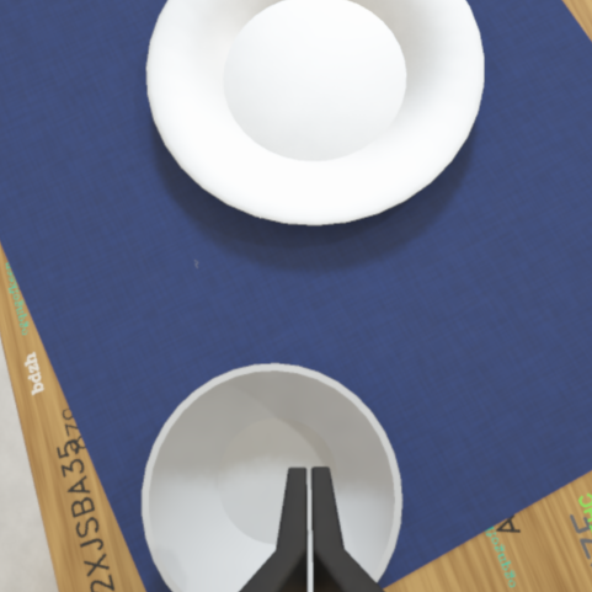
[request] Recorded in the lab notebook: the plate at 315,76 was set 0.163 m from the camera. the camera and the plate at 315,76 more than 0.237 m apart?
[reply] Nope.
